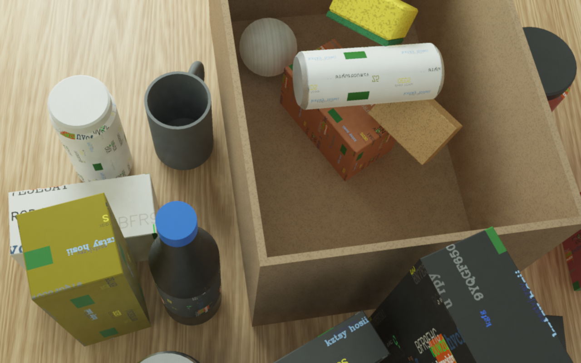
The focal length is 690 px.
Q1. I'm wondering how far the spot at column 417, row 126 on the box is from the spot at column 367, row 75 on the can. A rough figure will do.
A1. 9 cm

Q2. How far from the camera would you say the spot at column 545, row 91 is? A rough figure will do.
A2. 68 cm

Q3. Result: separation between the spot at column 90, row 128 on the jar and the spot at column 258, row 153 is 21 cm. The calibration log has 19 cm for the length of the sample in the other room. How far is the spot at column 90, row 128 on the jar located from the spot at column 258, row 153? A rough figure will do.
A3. 21 cm

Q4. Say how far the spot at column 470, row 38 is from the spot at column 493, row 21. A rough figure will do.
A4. 6 cm

